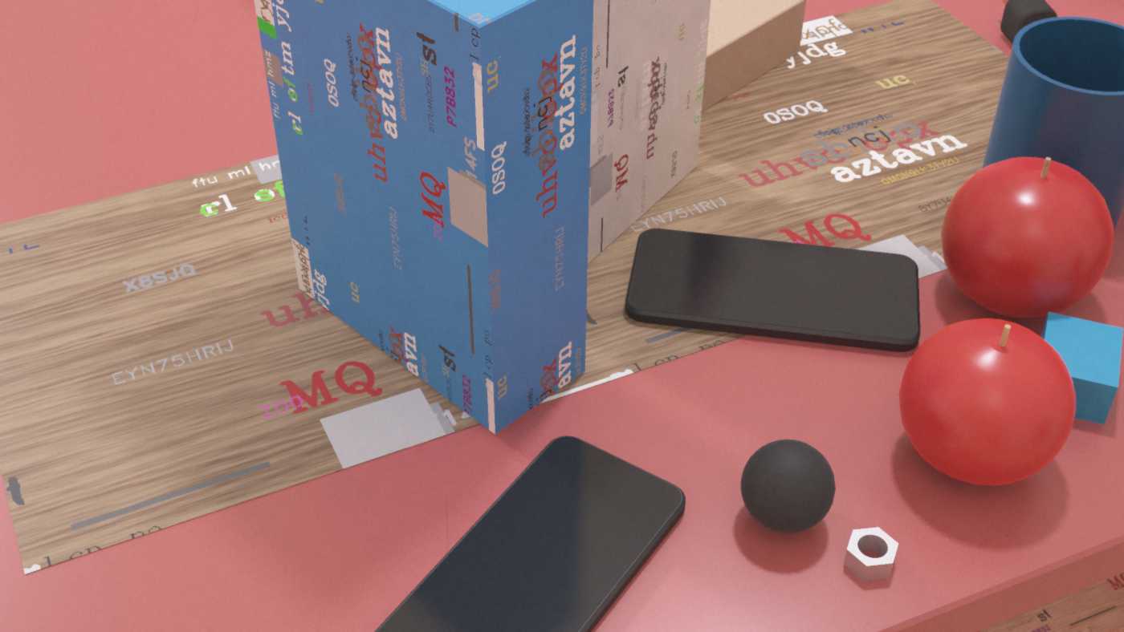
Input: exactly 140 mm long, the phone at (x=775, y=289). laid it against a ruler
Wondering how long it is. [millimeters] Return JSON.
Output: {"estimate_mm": 140}
